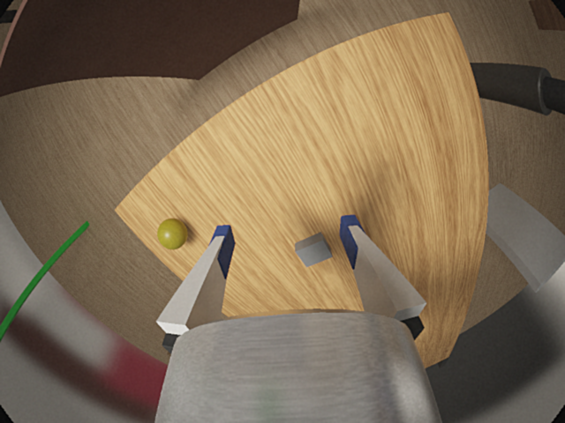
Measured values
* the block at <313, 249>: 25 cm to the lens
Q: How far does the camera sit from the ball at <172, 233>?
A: around 22.2 cm
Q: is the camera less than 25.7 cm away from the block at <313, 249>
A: yes
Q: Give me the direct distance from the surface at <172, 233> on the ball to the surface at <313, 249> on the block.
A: around 16.8 cm
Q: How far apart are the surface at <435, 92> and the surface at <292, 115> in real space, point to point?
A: around 16.2 cm
